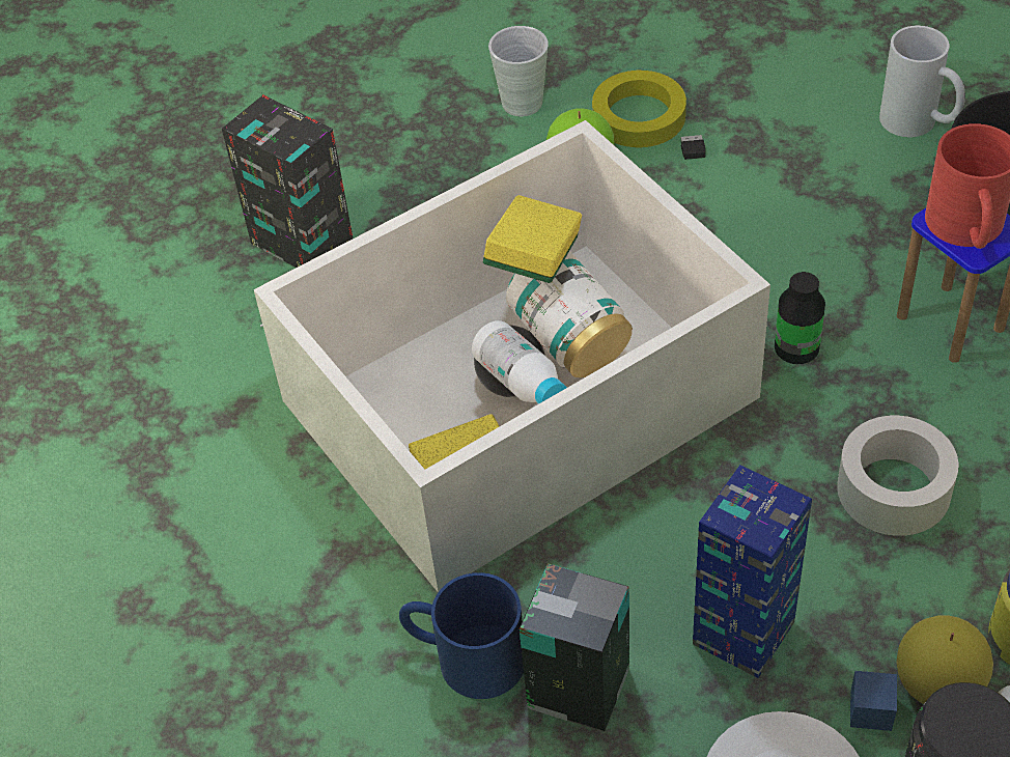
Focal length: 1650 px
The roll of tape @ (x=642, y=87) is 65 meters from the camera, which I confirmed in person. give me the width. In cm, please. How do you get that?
65 meters can't be right, so I'll go by the picture.
Depth ≈ 197.0 cm
Opposite edges: (592, 108), (684, 108)
Apparent span = 684 - 592 = 92 px
True span = depth * apparent span / focal length = 197.0 * 92 / 1650 = 11.0 cm
